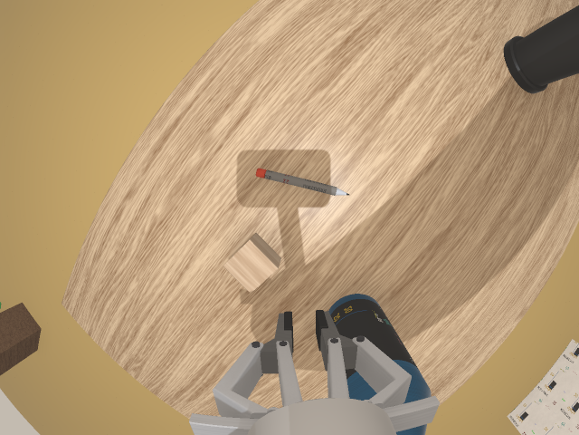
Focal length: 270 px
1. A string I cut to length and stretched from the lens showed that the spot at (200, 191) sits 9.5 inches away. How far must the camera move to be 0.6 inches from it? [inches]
That comes to 8.9 inches.
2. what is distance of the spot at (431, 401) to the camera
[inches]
2.7 inches.
